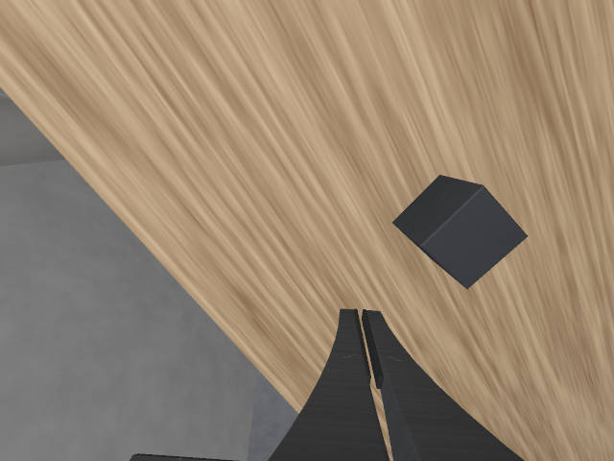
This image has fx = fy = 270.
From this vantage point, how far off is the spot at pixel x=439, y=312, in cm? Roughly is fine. 20 centimeters
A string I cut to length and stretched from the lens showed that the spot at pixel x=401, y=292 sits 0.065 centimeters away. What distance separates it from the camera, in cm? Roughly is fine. 0.065 centimeters can't be right. It looks like about 19 centimeters.
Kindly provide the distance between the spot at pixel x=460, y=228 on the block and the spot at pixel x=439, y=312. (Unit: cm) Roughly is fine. 9 centimeters
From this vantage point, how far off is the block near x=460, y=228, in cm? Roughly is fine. 14 centimeters
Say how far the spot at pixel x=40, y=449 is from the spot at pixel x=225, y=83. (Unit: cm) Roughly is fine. 49 centimeters
